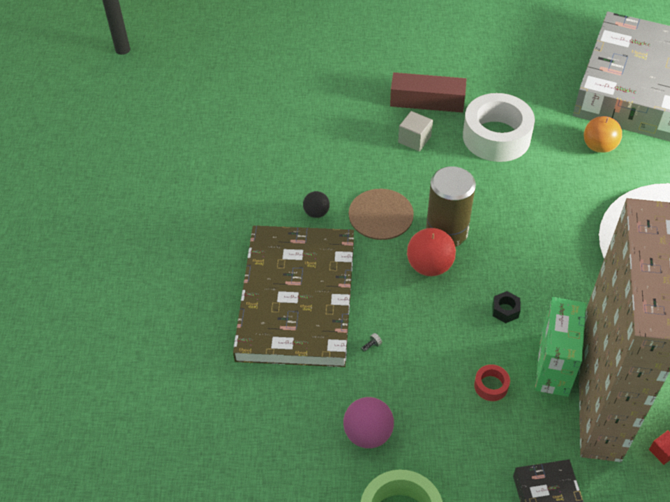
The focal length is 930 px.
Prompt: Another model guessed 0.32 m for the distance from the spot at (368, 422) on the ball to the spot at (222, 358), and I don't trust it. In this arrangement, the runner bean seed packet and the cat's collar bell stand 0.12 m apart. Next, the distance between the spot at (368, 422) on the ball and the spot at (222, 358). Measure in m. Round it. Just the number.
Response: 0.25

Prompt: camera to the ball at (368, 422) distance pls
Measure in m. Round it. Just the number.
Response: 1.19

